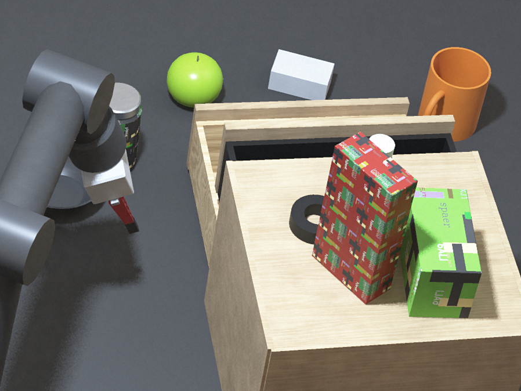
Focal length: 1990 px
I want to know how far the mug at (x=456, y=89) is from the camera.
Somewhere near 2.75 metres.
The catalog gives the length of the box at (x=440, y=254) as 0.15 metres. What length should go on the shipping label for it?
Using the given value, 0.15 metres.
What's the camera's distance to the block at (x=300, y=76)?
The camera is 2.85 metres from the block at (x=300, y=76).
